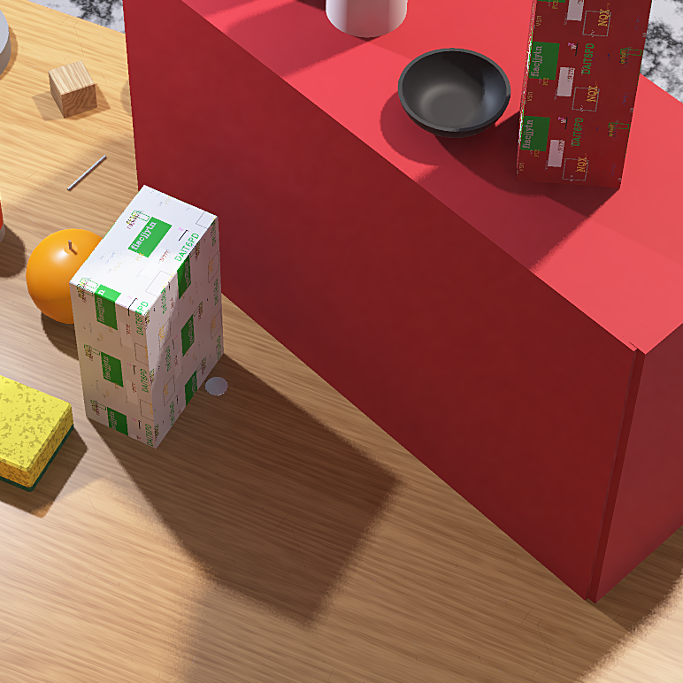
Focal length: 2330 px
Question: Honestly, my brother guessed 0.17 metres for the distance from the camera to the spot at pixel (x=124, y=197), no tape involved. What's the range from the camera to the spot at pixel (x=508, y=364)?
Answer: Around 1.67 metres

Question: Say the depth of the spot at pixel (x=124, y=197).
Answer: Around 2.03 metres

